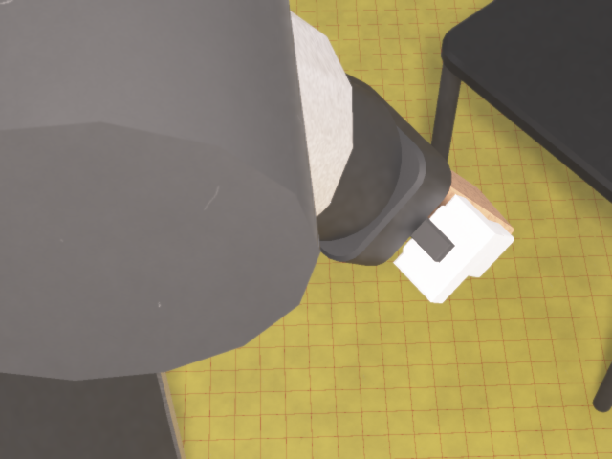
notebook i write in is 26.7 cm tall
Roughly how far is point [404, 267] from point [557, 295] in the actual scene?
141.4 cm
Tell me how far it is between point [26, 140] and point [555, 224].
171.4 cm
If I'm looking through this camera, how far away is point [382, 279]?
179.3 cm
